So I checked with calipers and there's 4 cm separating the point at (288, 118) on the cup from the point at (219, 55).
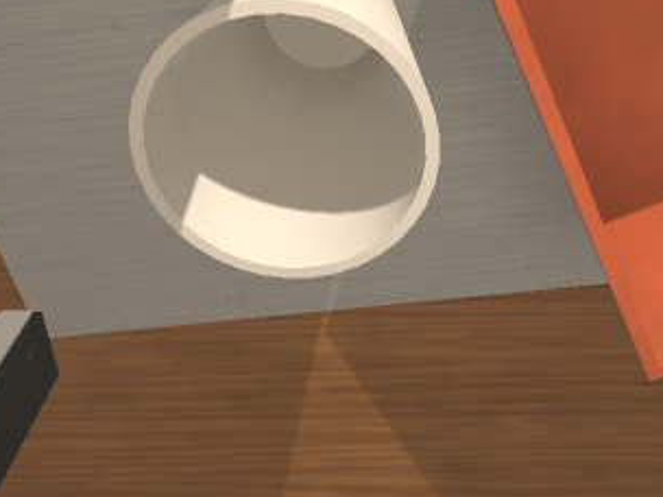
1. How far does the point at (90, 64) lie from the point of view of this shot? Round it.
33 cm
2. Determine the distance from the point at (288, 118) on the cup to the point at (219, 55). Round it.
4 cm
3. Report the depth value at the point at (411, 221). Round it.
21 cm
